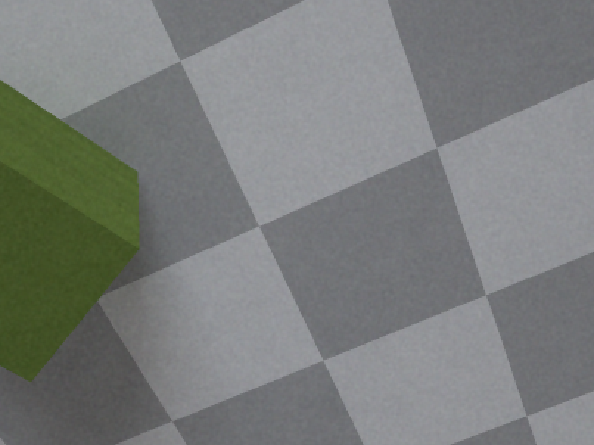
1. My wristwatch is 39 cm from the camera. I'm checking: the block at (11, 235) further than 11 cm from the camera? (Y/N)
N
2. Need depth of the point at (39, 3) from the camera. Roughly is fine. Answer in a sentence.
The point at (39, 3) sits about 10 cm away.
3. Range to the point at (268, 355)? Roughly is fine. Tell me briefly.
Roughly 13 cm.
